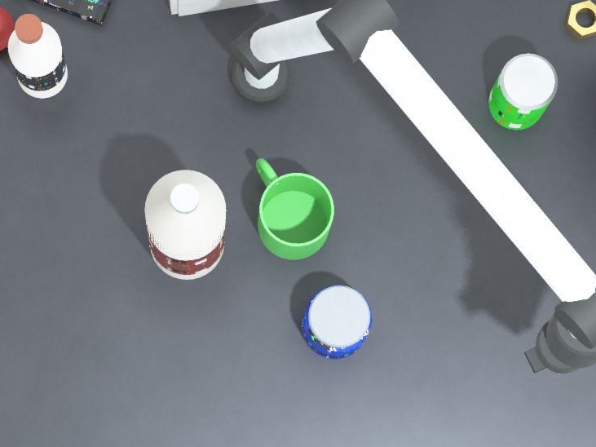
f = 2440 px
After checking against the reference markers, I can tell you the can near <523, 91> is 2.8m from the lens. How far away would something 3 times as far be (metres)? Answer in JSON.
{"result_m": 8.4}
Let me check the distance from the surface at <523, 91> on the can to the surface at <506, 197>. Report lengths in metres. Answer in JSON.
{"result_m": 0.5}
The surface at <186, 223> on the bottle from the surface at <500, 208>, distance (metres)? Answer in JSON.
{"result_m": 0.4}
